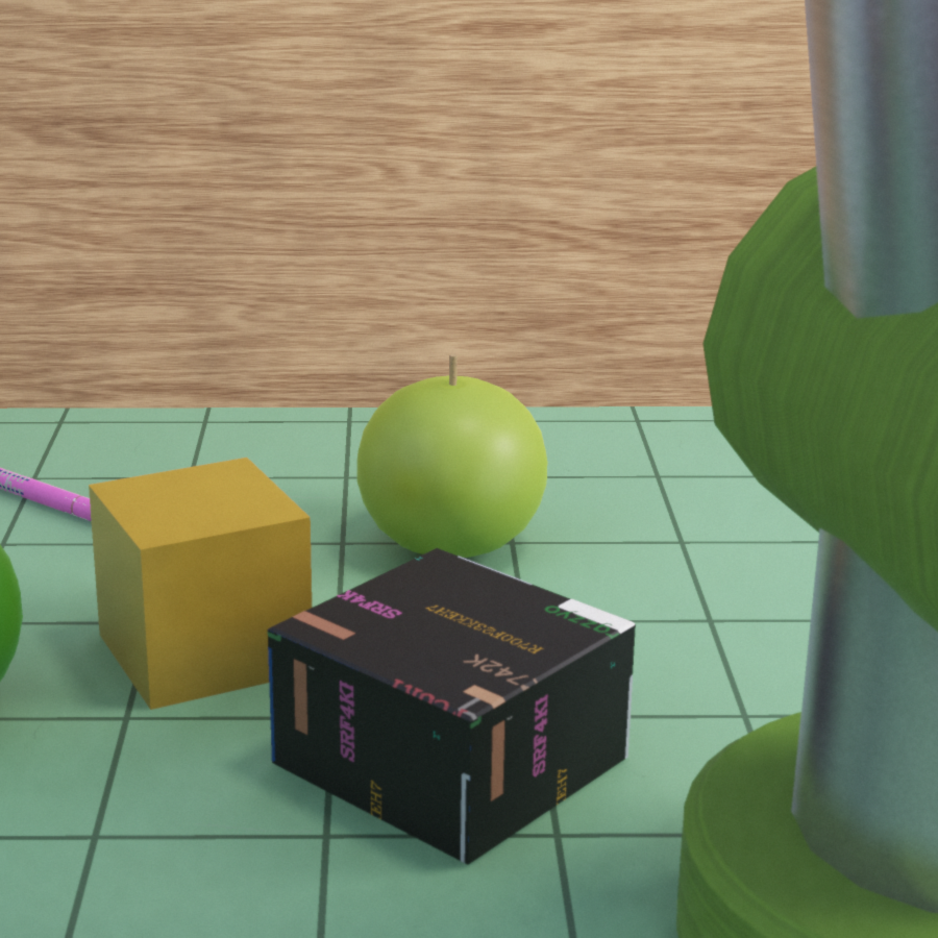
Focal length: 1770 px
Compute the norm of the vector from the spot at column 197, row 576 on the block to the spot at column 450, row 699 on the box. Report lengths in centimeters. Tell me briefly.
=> I'd say 10 cm.
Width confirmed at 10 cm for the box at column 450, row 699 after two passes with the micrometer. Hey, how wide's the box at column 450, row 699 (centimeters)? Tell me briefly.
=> You said it's 10 cm.
